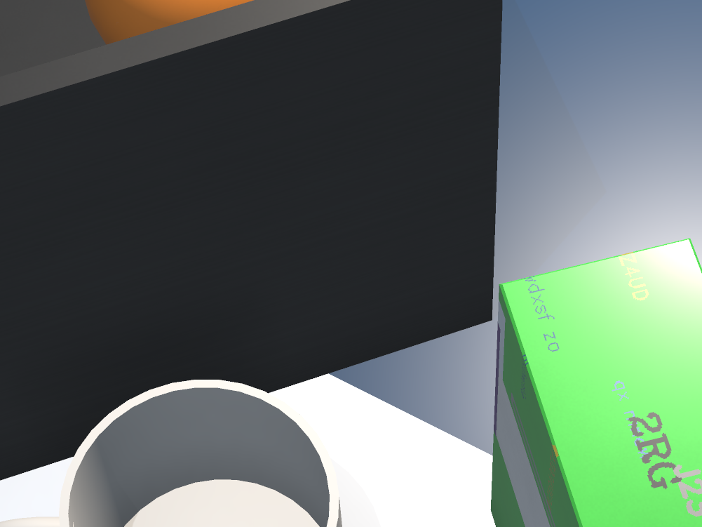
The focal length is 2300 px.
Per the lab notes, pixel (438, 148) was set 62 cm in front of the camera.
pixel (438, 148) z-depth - 62 cm
